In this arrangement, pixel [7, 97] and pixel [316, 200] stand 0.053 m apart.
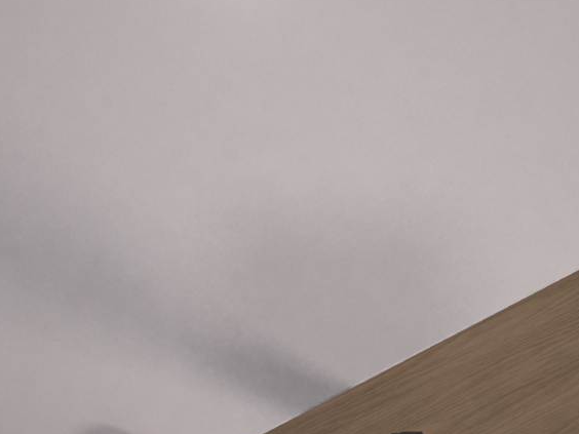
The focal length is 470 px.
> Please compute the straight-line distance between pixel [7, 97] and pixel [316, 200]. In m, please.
From what you told me, 0.053 m.
